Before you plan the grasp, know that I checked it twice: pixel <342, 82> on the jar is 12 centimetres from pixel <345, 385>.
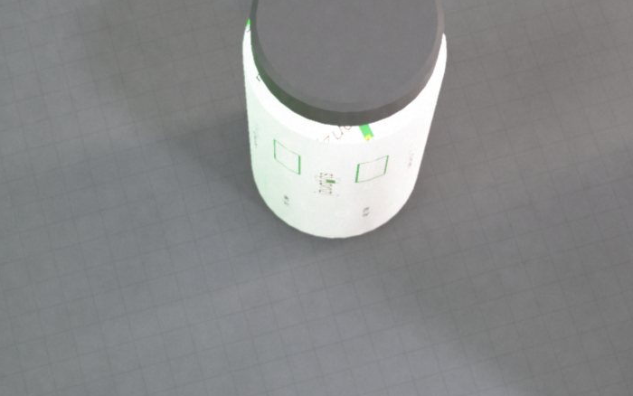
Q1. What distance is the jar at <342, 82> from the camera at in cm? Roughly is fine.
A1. 34

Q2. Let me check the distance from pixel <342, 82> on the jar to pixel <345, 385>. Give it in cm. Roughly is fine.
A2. 12

